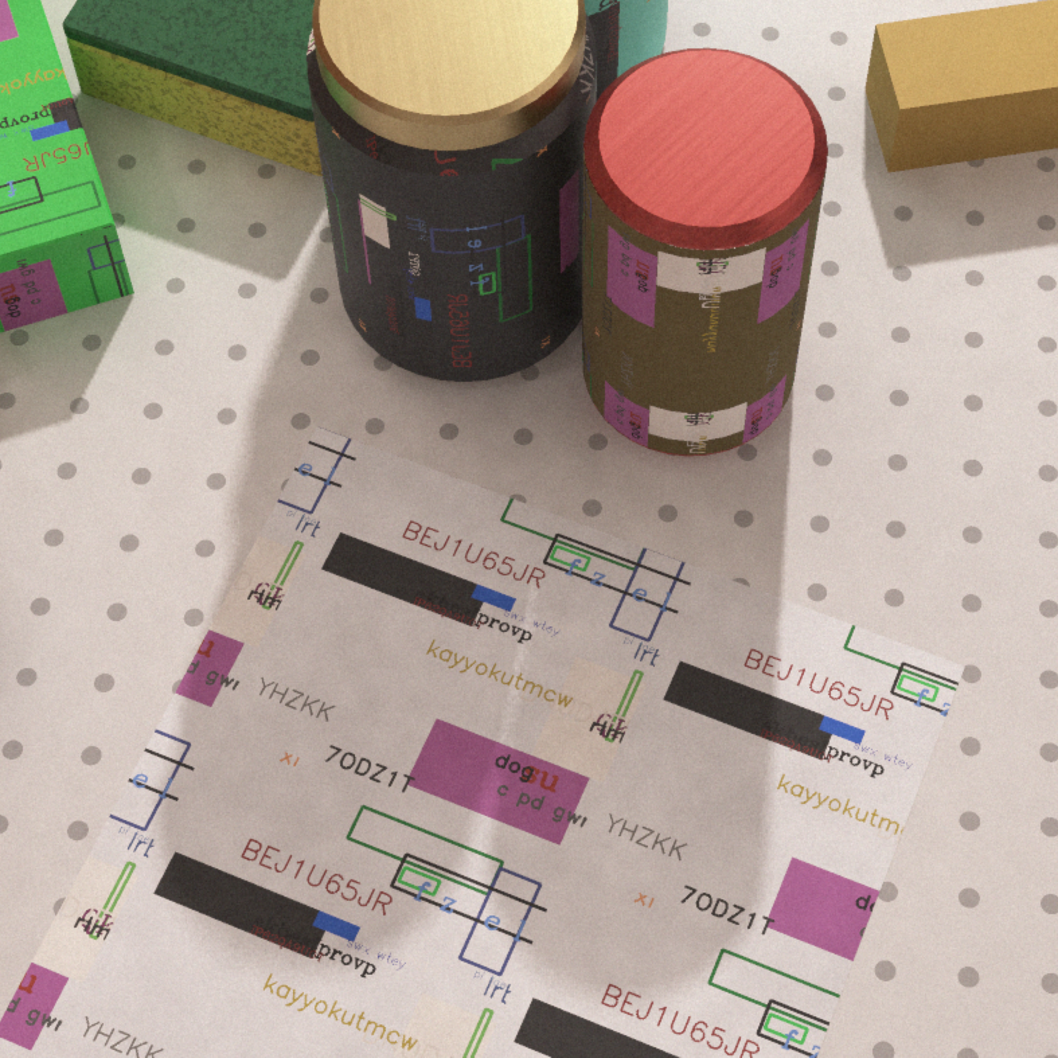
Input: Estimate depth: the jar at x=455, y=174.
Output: About 684mm
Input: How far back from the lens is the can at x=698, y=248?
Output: About 670mm
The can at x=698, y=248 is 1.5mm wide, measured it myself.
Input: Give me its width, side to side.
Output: About 63mm, going by the photo. Is 1.5mm a typo?
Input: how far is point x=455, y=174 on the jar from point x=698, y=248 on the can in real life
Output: About 70mm
